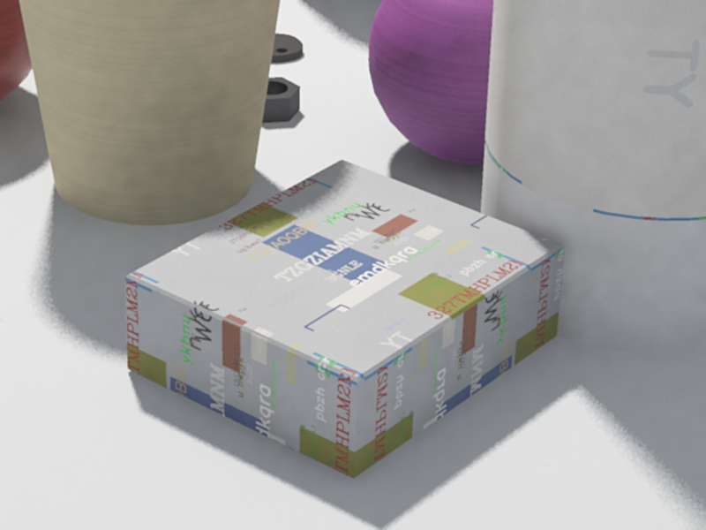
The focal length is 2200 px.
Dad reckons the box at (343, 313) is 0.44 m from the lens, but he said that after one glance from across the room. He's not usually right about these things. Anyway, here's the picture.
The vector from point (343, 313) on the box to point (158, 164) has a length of 0.11 m.
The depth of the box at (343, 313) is 0.54 m.
